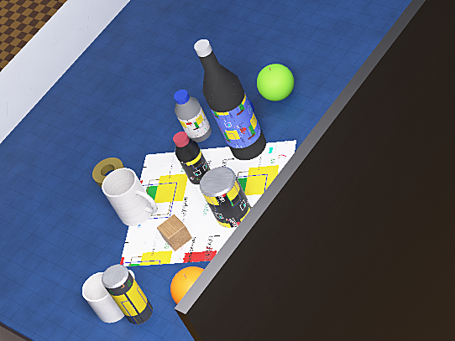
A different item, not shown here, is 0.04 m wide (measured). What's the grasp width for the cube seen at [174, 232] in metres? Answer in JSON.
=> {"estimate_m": 0.05}
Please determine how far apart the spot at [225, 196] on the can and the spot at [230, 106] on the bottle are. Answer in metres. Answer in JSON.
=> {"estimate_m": 0.19}
